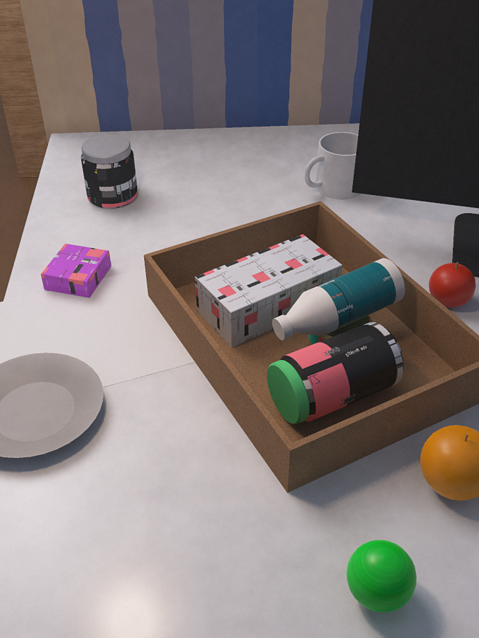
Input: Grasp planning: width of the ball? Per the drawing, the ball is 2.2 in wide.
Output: That's given as 2.2 in.
